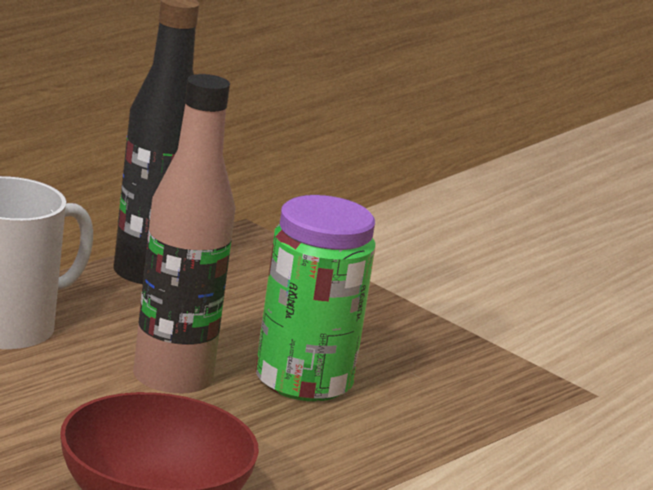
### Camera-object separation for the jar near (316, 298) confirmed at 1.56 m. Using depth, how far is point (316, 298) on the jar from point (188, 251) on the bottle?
Roughly 0.11 m.

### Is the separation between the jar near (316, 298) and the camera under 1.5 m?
No.

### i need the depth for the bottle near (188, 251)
Roughly 1.54 m.

